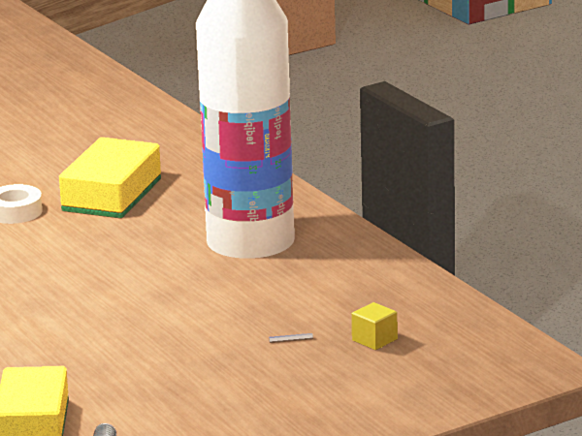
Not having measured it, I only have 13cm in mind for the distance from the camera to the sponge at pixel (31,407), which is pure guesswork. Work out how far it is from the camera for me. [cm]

213cm

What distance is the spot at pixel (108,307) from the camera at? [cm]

237cm

